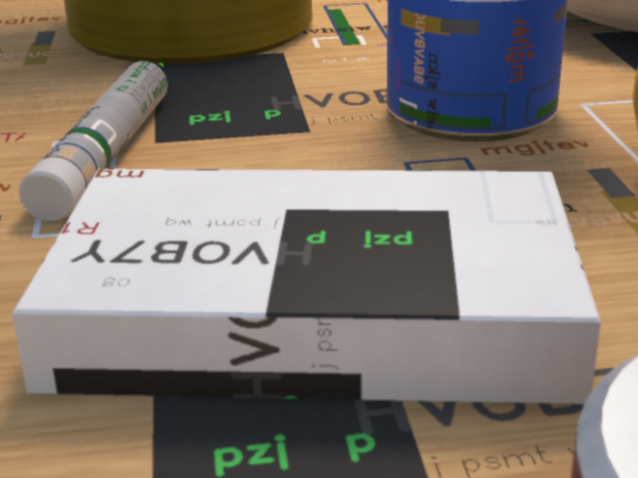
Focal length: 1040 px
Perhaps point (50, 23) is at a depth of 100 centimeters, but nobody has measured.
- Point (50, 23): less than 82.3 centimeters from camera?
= yes
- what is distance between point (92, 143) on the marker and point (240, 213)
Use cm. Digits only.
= 9
